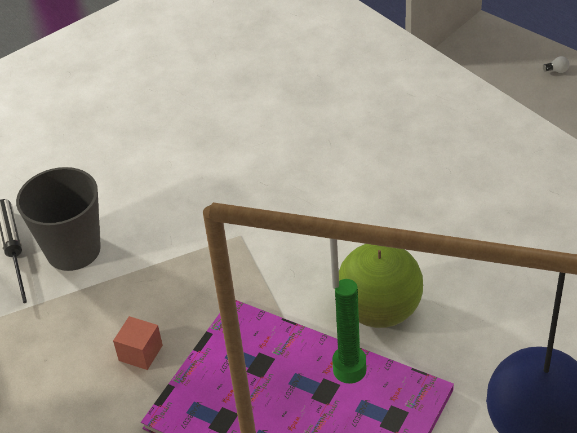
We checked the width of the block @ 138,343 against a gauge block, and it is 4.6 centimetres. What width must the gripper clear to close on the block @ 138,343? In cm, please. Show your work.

Physical span ≈ 4.6 cm (your figure)
Answer: 4.6 cm
